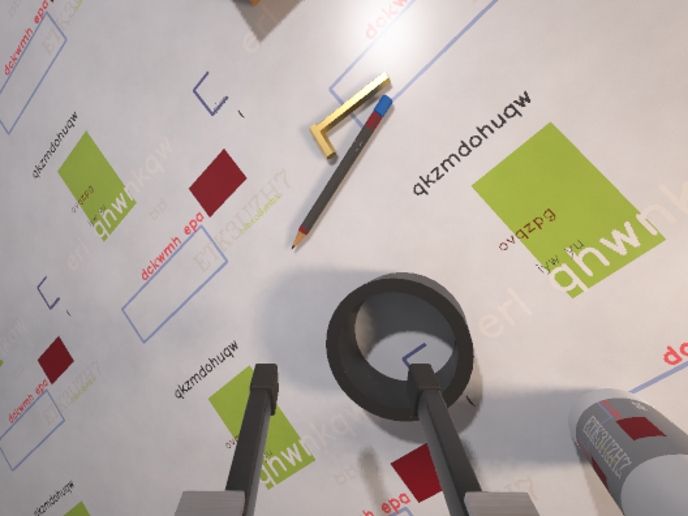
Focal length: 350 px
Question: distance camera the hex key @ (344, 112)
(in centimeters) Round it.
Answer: 27 cm

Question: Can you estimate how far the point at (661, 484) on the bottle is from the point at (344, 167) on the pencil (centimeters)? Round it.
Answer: 24 cm

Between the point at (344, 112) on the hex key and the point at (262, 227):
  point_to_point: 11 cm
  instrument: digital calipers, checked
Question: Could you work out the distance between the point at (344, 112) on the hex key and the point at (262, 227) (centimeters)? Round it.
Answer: 11 cm

